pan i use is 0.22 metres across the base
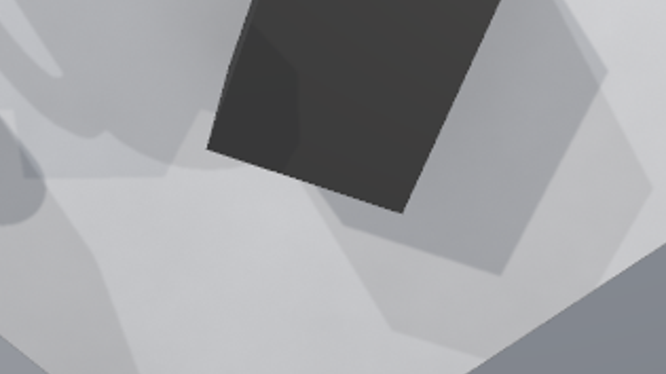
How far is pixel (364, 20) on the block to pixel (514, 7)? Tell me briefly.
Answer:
Around 0.08 metres, point to point.
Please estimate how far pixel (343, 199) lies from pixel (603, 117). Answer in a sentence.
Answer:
They're about 0.09 metres apart.
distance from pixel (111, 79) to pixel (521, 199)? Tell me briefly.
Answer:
0.14 metres or so.
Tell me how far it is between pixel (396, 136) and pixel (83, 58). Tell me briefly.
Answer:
Around 0.11 metres, point to point.
